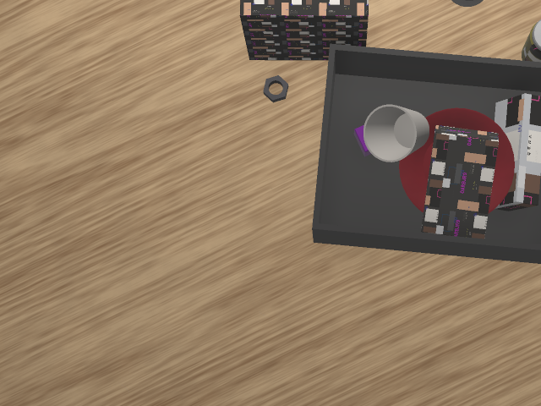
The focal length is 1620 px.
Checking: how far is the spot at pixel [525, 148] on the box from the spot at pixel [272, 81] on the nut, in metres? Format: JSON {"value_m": 0.44}
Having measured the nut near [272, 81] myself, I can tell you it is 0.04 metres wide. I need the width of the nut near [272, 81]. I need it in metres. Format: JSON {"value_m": 0.04}
